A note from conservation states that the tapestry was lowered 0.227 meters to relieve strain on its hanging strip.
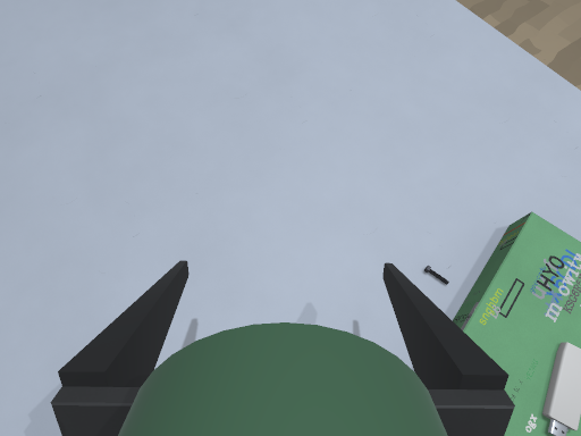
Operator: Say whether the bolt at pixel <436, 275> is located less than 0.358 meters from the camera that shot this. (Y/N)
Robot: Y.
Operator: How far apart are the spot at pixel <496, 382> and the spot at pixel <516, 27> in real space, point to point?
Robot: 1.663 meters.
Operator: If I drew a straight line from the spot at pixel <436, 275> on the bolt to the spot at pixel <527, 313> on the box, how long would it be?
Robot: 0.054 meters.
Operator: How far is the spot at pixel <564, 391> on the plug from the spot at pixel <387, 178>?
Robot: 0.164 meters.
